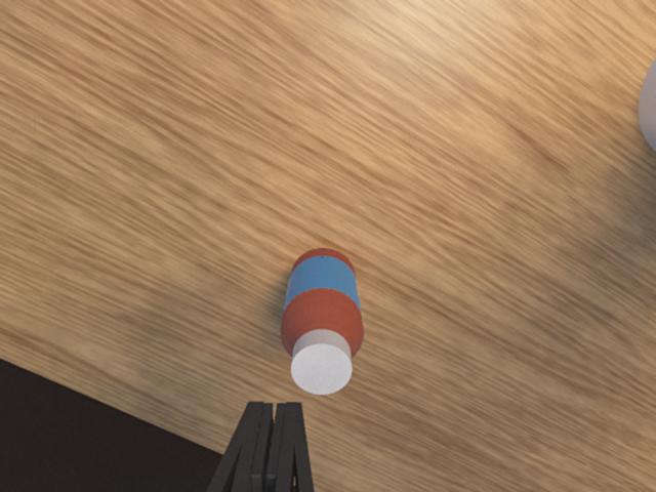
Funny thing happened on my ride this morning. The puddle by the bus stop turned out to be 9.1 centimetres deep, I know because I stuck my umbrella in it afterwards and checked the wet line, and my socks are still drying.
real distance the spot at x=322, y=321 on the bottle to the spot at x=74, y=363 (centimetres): 23.1
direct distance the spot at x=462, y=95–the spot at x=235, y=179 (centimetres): 15.4
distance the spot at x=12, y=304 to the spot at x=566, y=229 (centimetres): 40.2
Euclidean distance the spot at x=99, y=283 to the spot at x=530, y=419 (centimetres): 35.7
